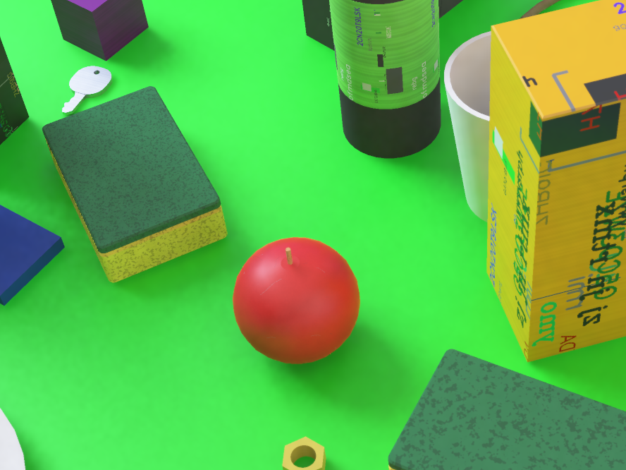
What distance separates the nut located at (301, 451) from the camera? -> 60.1 cm.
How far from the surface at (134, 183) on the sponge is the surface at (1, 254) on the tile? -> Just about 8.6 cm.
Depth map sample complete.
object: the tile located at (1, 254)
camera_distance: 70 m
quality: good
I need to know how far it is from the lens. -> I think there's been a mix-up: it looks like 70 cm, not 70 m.
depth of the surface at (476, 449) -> It's roughly 55.3 cm from the lens.
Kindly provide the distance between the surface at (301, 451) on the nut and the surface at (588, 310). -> About 15.7 cm.
